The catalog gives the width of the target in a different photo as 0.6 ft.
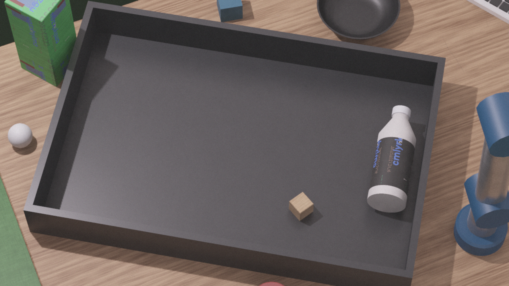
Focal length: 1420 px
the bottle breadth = 0.2 ft
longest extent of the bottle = 0.6 ft
